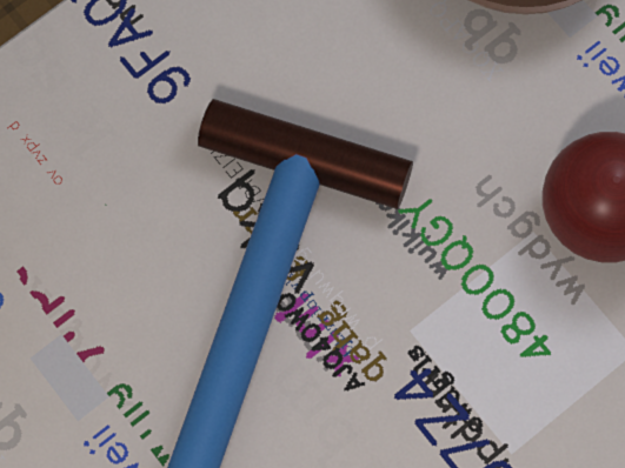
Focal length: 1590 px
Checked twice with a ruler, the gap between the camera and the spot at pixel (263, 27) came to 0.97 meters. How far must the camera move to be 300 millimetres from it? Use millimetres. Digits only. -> 670
